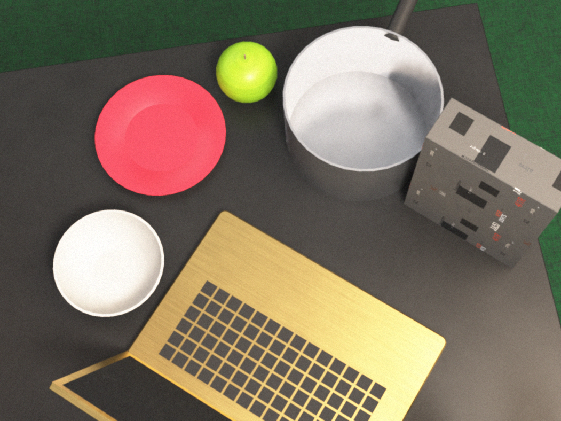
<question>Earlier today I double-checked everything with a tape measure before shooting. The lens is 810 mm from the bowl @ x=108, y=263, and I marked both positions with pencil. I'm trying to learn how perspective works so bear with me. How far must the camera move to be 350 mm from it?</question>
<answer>460 mm</answer>
